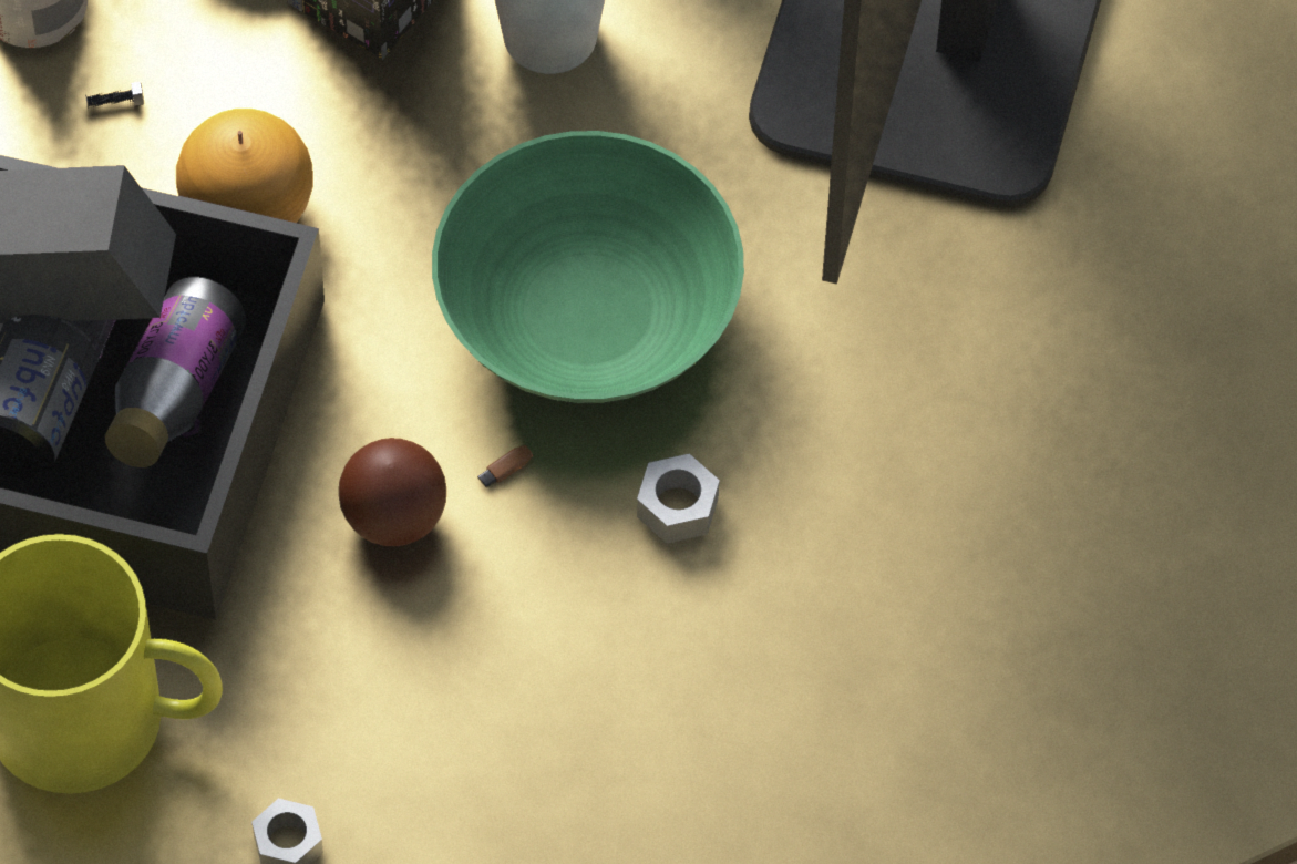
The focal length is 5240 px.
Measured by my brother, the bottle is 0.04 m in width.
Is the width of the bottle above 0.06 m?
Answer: no
